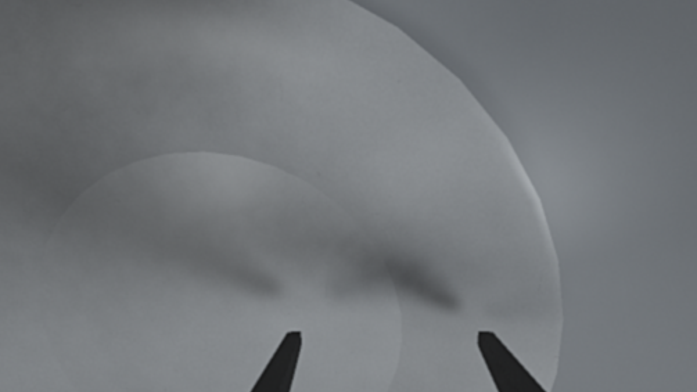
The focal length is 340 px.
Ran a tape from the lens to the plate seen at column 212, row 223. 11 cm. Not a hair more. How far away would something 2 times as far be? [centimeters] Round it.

22 cm

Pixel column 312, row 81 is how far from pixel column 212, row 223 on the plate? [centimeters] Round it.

about 6 cm

